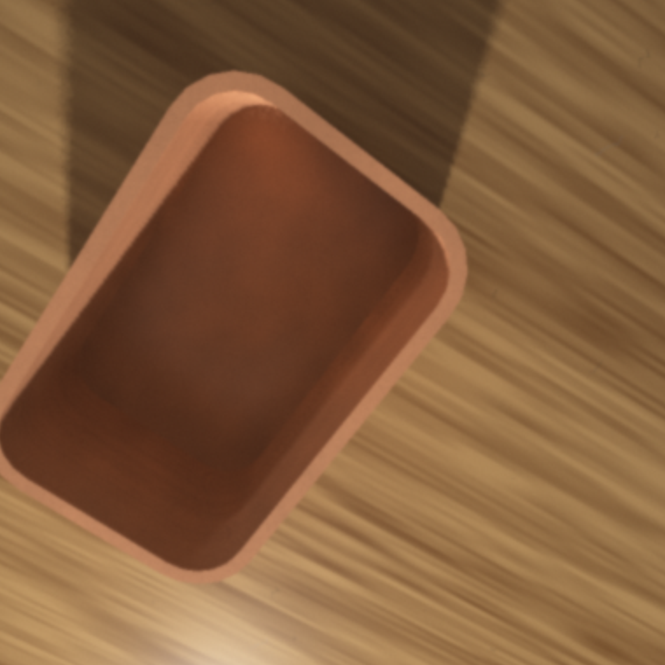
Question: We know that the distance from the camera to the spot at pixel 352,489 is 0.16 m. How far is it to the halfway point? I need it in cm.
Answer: 8 cm

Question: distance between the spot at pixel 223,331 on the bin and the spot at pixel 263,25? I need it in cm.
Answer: 6.1 cm

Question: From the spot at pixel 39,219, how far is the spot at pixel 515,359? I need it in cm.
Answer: 10.6 cm

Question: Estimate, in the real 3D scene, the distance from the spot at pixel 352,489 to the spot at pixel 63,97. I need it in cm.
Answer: 10.4 cm

